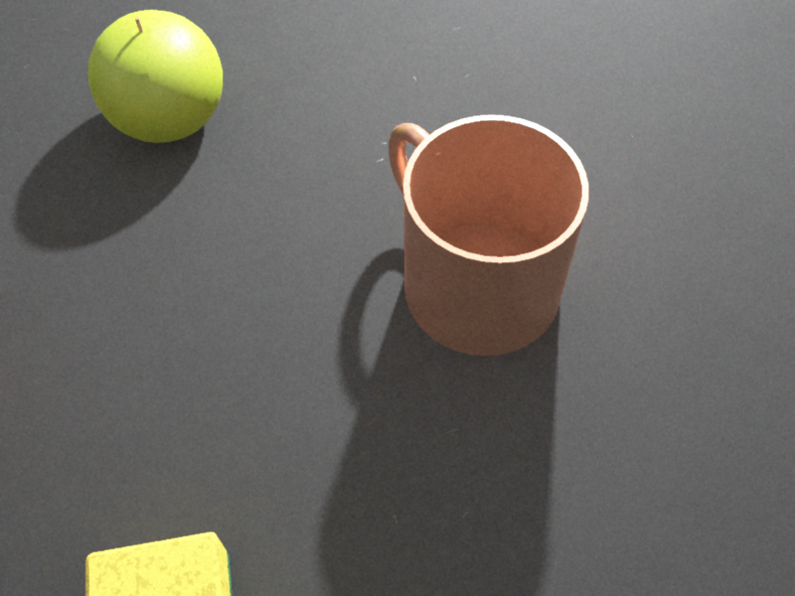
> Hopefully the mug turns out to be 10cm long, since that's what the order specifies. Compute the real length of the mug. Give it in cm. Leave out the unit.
12.9
